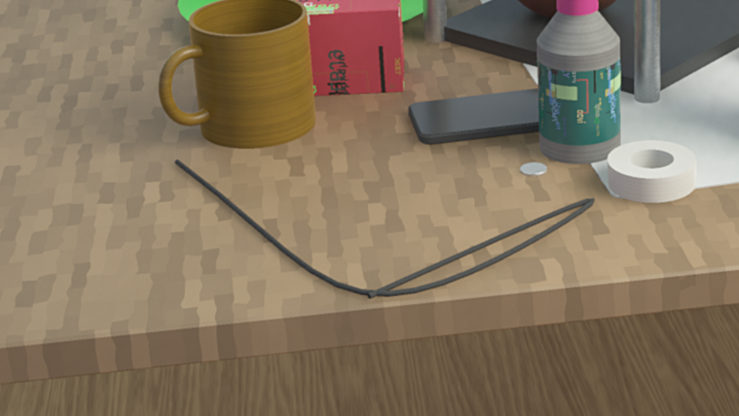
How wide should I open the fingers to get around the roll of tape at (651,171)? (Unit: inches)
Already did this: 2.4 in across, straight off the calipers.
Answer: 2.4
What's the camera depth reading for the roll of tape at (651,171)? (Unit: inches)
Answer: 46.9
